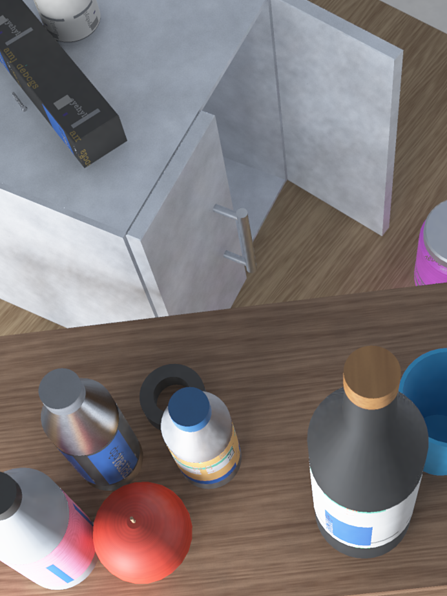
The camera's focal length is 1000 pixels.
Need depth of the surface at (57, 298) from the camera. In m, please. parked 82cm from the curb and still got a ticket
1.06
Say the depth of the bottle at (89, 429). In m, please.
0.711
